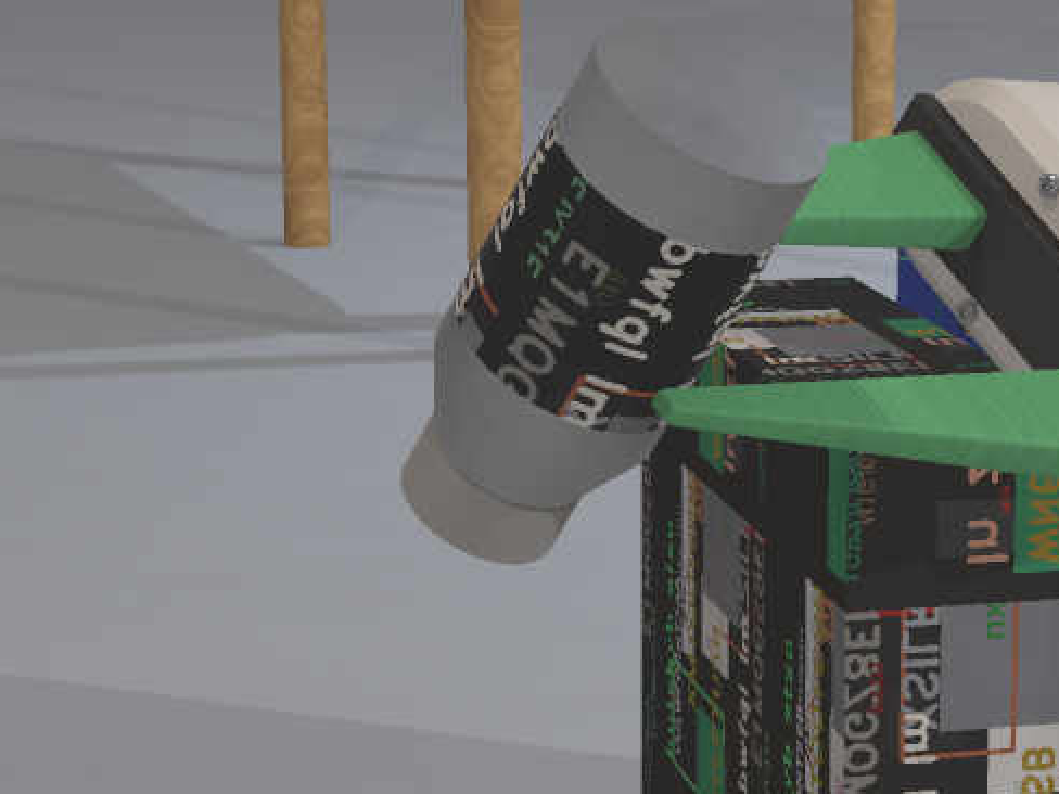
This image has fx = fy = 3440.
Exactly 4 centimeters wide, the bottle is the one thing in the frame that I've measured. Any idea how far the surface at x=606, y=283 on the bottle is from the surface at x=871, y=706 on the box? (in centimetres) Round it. Roughly 22 centimeters
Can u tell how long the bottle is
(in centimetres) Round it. Roughly 10 centimeters
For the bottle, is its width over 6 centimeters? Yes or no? No
